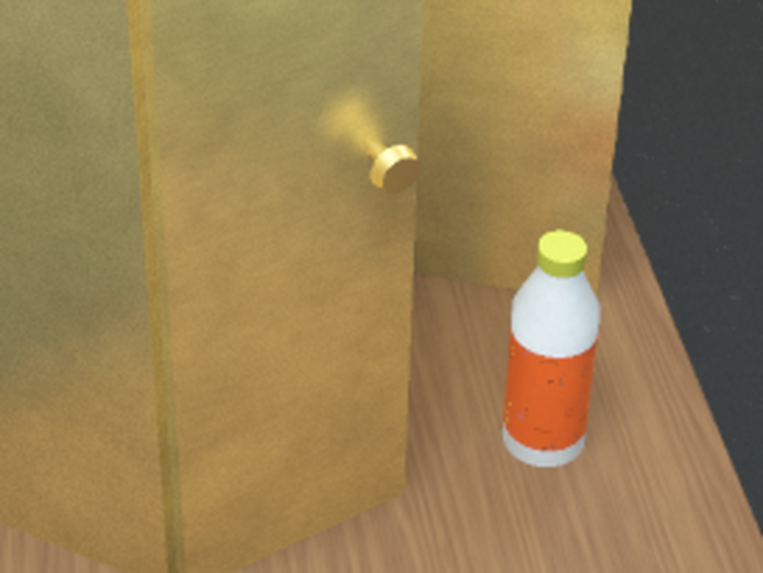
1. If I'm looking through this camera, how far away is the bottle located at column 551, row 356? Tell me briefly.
Approximately 1.146 meters.
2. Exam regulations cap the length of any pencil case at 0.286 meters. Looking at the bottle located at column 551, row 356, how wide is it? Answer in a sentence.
I'd say 0.053 meters.
